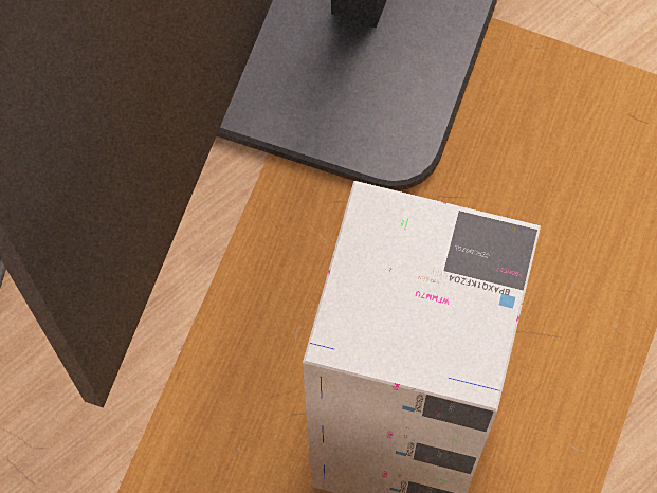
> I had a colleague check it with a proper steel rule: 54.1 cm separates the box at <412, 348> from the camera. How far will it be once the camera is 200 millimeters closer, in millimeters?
Going by the figure you gave, it's 341 millimeters.
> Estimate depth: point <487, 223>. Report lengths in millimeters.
558 millimeters from the camera.
